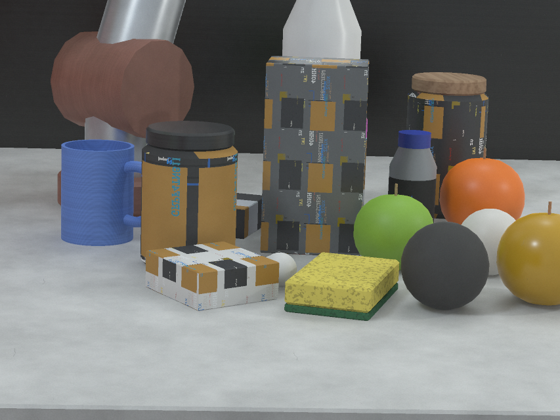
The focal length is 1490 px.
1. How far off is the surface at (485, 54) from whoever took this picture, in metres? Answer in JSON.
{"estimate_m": 1.829}
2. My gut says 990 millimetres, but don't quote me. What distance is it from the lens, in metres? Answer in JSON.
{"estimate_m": 1.829}
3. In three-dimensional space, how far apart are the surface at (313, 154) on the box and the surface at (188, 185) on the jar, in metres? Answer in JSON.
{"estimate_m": 0.138}
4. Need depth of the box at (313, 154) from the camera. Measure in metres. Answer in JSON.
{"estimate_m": 1.302}
